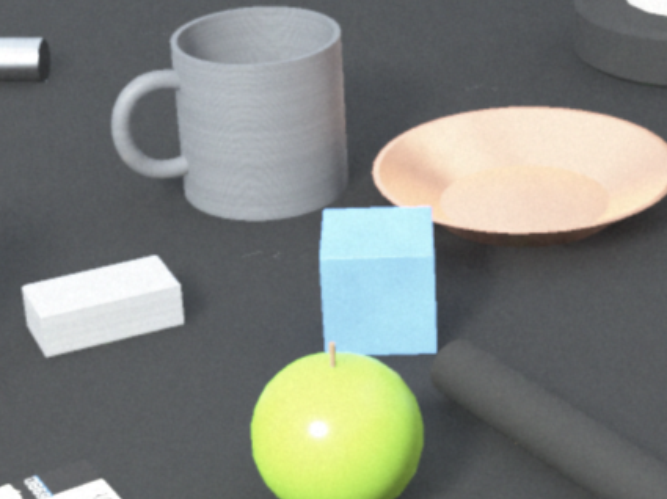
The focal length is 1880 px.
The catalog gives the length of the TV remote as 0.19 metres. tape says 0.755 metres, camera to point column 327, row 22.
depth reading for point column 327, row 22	0.755 metres.
